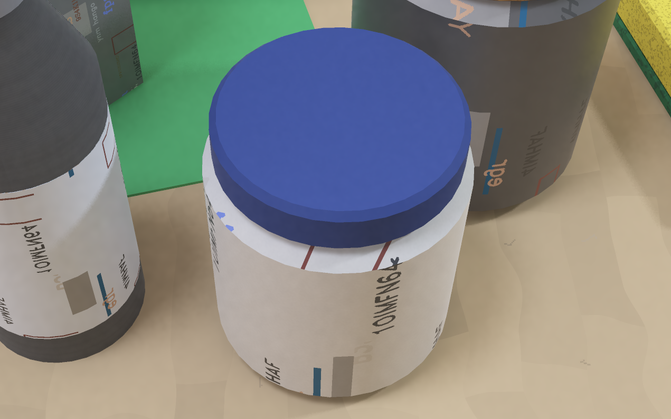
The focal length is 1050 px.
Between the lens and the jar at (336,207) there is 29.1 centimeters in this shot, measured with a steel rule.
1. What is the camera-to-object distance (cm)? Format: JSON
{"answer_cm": 29.1}
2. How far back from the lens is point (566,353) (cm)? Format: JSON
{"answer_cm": 38.5}
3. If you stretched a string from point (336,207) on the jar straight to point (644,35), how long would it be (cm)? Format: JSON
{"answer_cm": 23.5}
